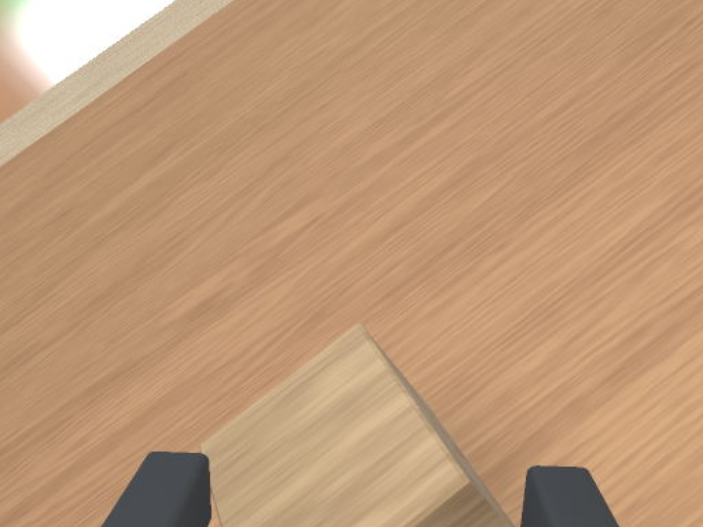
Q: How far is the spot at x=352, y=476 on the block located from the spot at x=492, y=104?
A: approx. 19.7 centimeters
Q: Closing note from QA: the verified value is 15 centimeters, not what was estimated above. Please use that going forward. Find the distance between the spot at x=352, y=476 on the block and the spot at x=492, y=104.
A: 15 centimeters
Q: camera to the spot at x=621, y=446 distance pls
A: approx. 11.8 centimeters
